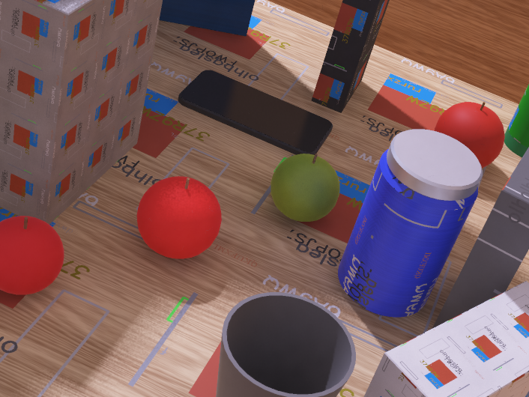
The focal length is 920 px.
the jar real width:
81 millimeters
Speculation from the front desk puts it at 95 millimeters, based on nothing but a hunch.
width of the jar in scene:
81 millimeters
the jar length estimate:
164 millimeters
